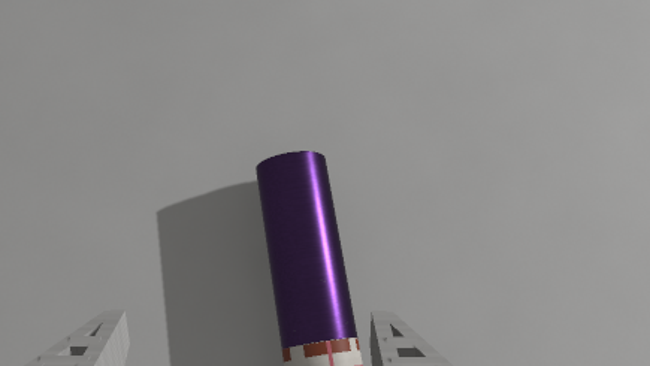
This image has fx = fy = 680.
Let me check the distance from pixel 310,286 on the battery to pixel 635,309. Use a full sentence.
From pixel 310,286 on the battery to pixel 635,309 it is 4.1 inches.
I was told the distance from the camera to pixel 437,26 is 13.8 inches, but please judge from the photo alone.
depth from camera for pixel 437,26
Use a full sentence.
The distance between the lens and pixel 437,26 is 9.3 inches.
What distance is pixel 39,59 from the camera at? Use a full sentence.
The range from the camera to pixel 39,59 is 8.4 inches.
